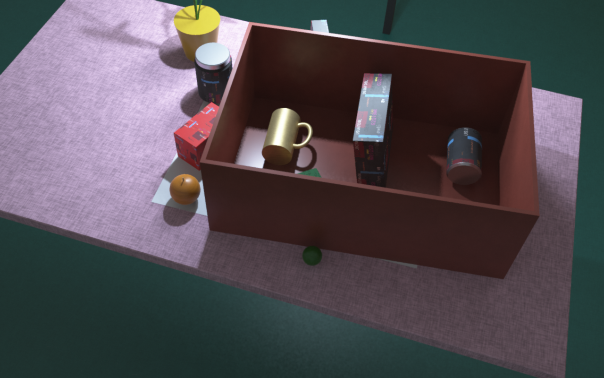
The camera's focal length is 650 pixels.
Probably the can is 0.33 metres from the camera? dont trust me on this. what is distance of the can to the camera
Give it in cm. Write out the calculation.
Physical size ≈ 7.1 cm
Endpoints: (447, 156), (481, 156)
Apparent size = 481 - 447 = 34 px
Distance from the camera = focal length * physical size / apparent size = 650 * 7.1 / 34 = 135.7 cm
